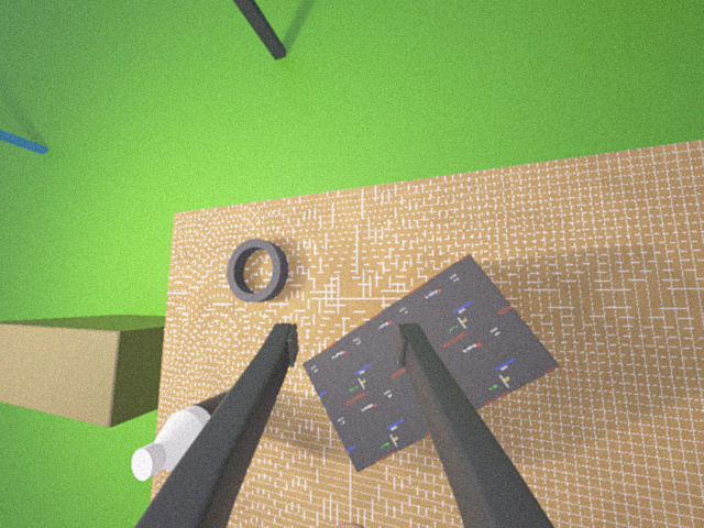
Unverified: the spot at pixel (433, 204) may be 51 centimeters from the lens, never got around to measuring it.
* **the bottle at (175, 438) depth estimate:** 30.2 centimeters.
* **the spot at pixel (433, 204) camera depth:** 36.8 centimeters.
